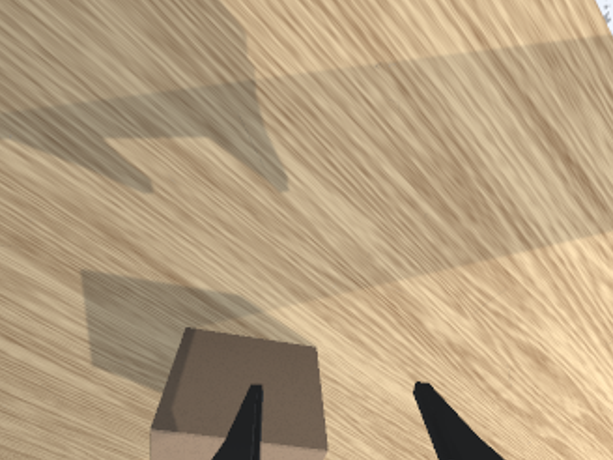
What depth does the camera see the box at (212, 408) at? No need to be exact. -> Depth: 15 cm.
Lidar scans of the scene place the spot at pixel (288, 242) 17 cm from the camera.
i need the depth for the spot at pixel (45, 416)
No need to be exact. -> The depth is 21 cm.
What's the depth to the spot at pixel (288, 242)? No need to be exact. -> The camera is 17 cm from the spot at pixel (288, 242).
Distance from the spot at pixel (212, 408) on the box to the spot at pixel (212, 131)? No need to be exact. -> Straight line: 12 cm.
